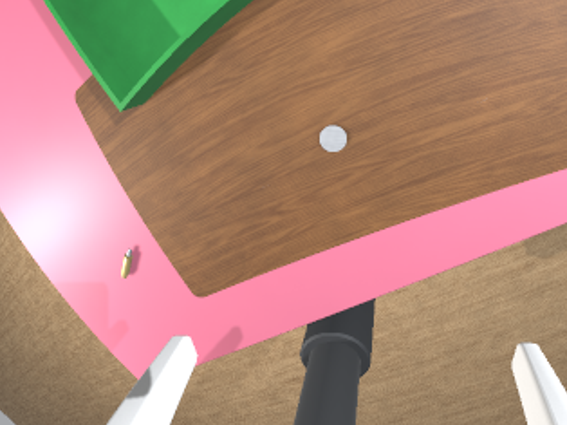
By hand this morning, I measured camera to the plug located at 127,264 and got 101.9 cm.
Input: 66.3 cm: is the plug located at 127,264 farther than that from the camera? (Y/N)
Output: Y.
